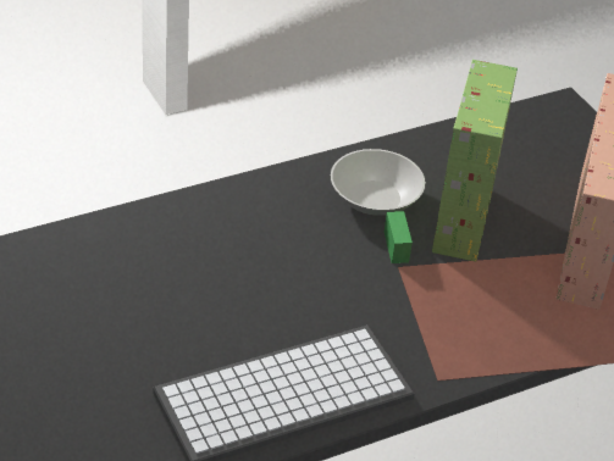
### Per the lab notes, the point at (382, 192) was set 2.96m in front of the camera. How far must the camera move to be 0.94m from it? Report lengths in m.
2.02m

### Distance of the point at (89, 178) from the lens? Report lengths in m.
4.42m

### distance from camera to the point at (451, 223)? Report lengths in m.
2.78m

